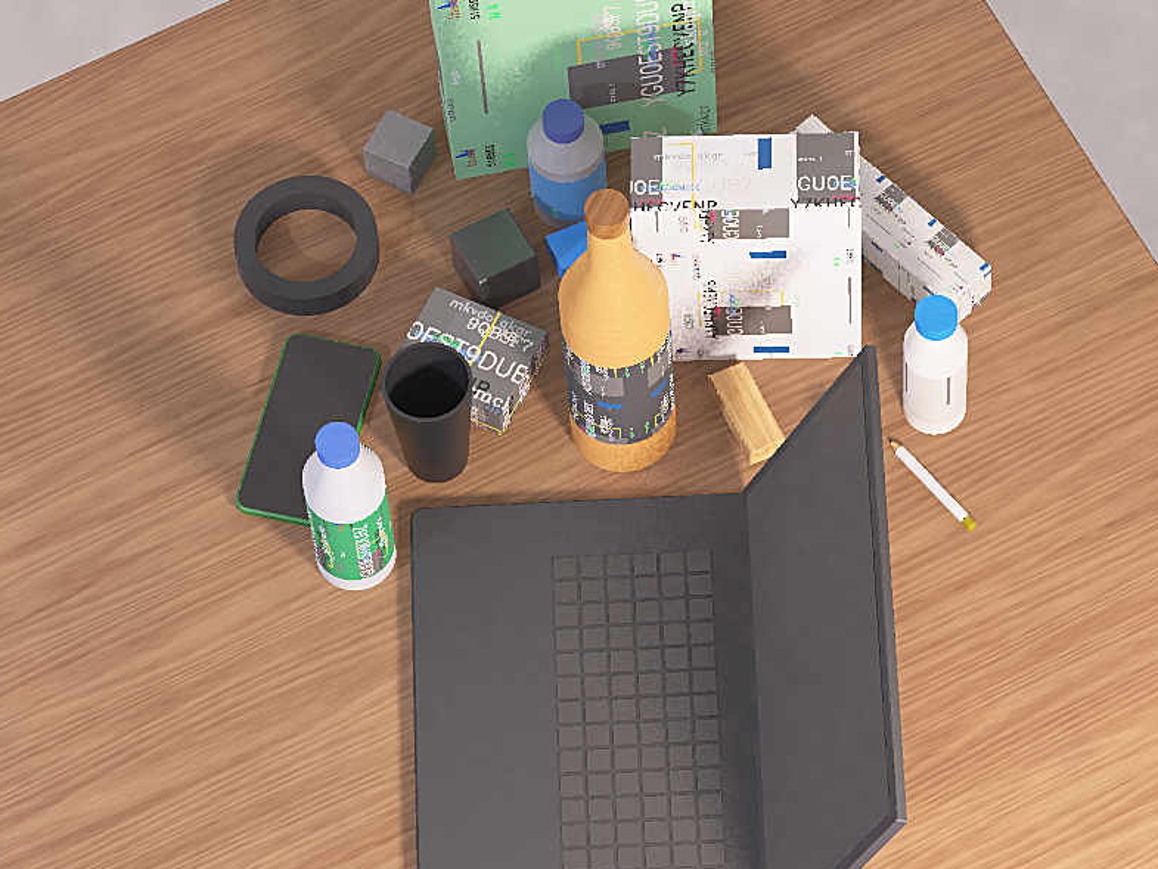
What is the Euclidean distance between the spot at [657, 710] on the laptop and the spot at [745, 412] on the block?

0.24 meters

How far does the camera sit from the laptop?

3.96 meters

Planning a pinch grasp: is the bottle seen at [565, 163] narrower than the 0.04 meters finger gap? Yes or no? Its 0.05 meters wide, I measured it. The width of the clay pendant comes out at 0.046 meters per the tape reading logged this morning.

no

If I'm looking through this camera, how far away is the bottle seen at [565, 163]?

3.84 meters

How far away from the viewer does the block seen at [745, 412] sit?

3.82 meters

